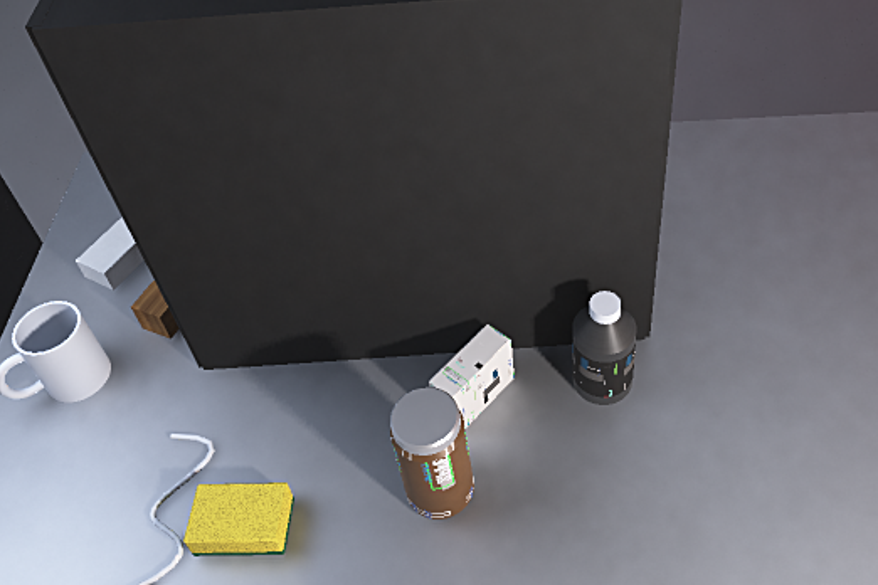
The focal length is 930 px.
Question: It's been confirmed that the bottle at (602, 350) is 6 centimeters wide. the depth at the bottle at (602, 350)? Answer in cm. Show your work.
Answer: Physical span ≈ 6.0 cm (your figure)
Endpoints: (572, 347), (634, 347)
Span in the image = 634 − 572 = 62 px
Distance = focal length × physical span ÷ span in the image = 930 × 6.0 ÷ 62 = 90.0 cm
